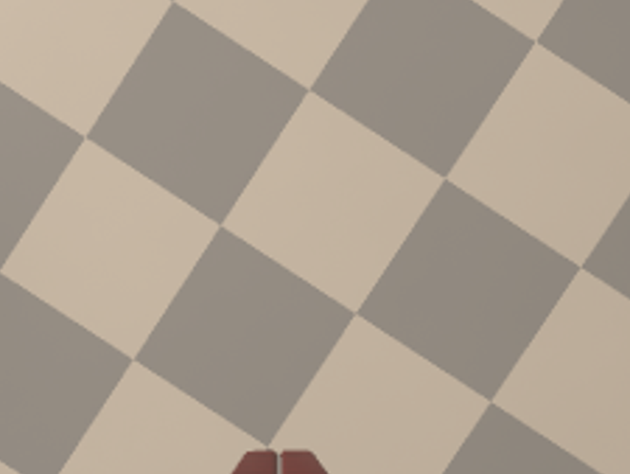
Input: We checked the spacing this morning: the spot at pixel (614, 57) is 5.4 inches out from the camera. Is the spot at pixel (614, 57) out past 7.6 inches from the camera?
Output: Nope
